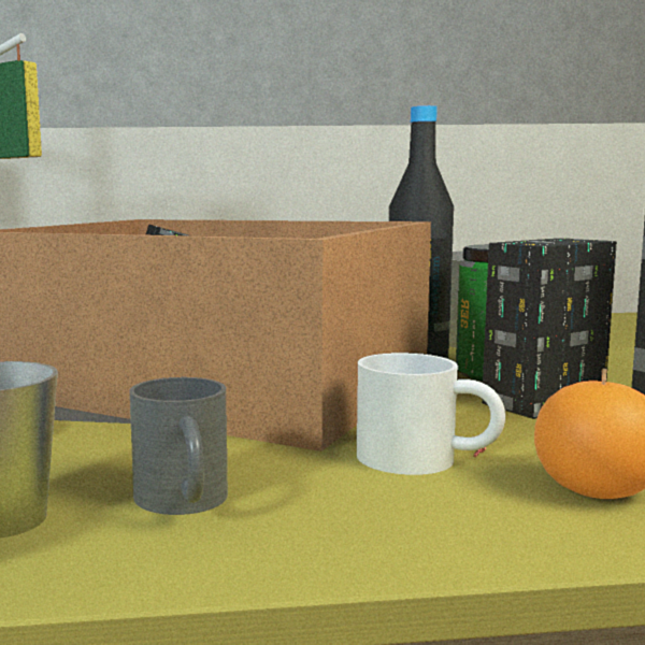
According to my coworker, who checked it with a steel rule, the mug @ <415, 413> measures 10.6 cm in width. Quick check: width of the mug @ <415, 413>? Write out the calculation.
Real size = 10.6 cm, as given
So the width is 10.6 cm.
